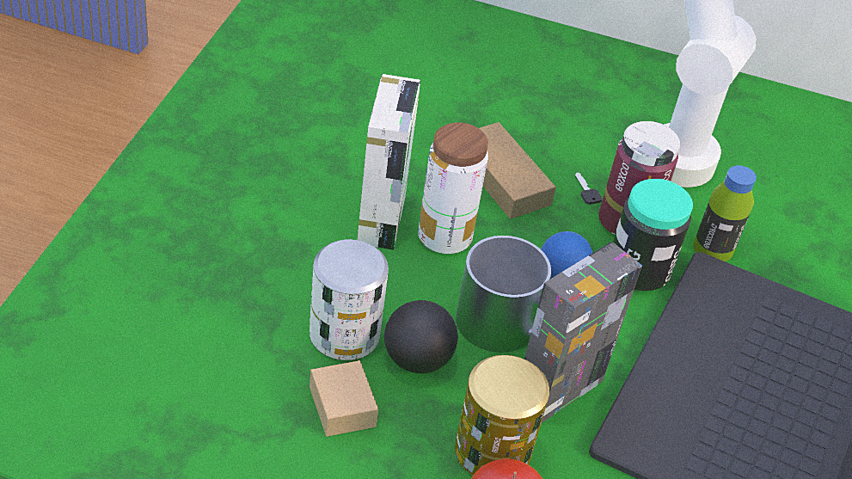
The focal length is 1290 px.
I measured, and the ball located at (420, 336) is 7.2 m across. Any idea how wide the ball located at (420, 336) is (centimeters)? 7.2 m can't be right. It looks like about 7.2 cm.
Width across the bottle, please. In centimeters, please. Something like 4.4 cm.
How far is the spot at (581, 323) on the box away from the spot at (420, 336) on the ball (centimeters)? Close to 16.3 cm.
